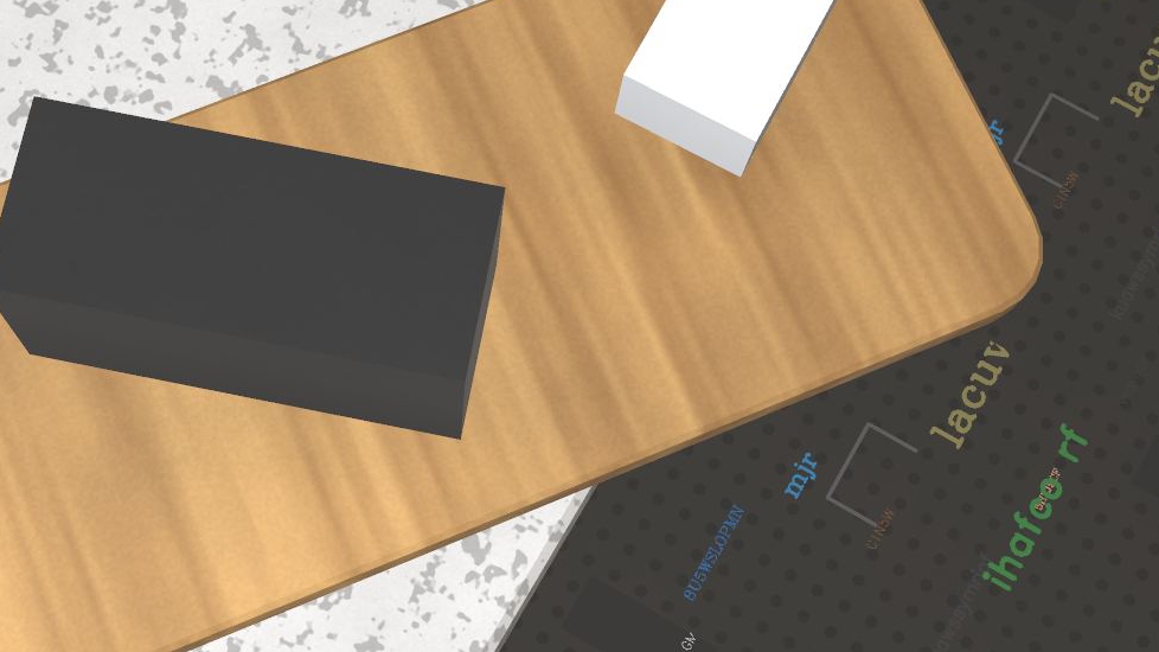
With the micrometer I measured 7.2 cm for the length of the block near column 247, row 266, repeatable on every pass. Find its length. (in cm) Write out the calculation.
Actual size = 7.2 cm (from the question)
So the length is 7.2 cm.
